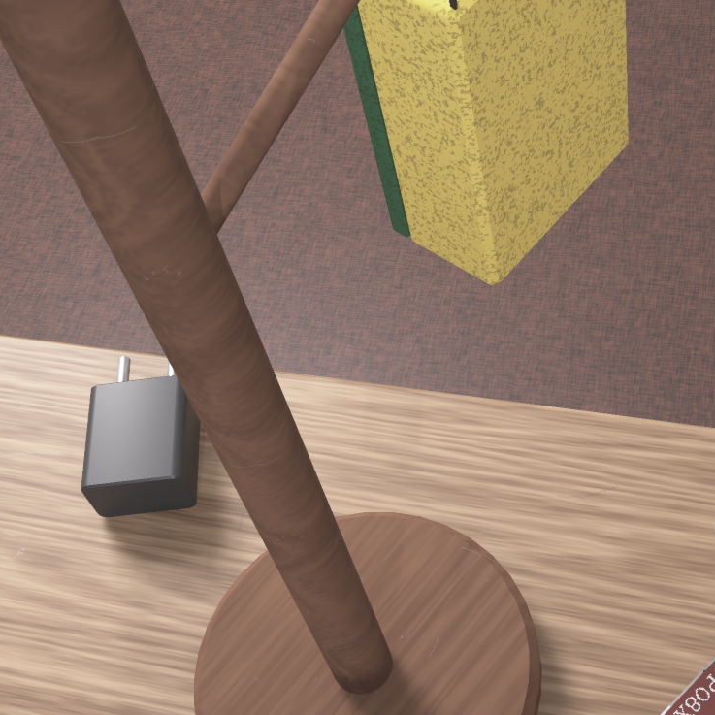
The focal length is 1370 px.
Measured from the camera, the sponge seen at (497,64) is 31.1 cm away.
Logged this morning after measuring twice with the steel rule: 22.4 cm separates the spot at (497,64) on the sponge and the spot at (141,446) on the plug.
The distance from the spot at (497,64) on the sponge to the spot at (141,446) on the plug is 22.4 cm.
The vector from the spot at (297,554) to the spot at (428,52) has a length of 13 cm.
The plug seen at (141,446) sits 49 cm from the camera.
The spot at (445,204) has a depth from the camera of 36.3 cm.
